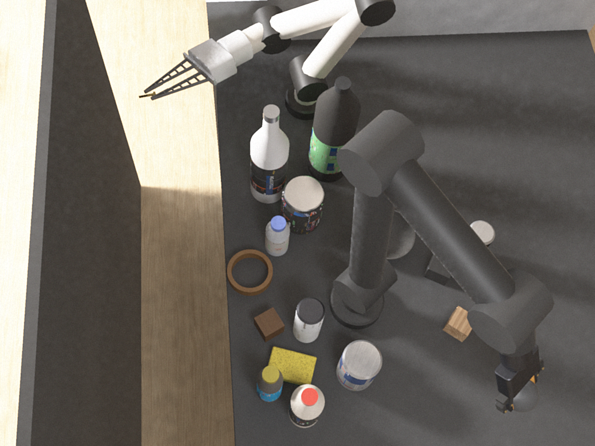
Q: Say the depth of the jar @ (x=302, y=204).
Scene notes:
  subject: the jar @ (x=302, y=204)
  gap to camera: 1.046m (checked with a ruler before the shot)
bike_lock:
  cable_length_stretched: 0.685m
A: 1.046m, as you mentioned.
